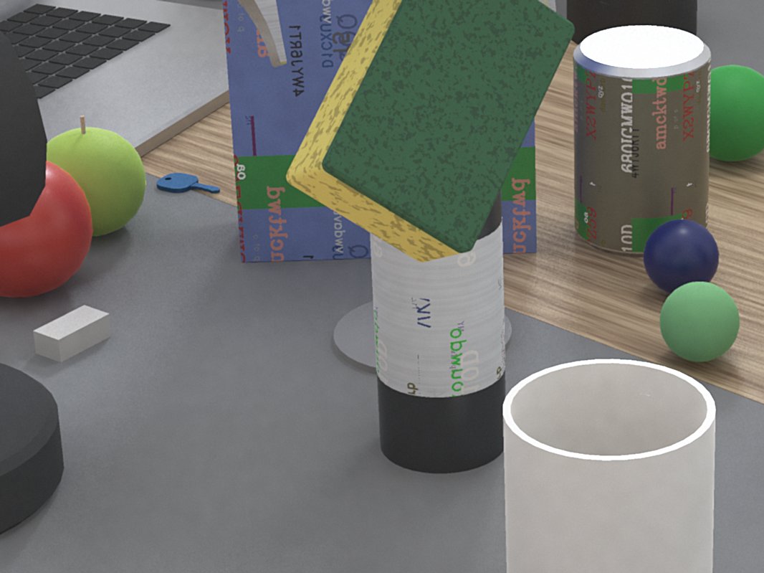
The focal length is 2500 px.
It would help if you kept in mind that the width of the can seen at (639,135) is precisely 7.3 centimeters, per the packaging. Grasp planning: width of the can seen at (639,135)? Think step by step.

Real size ≈ 7.3 cm (your figure)
Answer: 7.3 cm
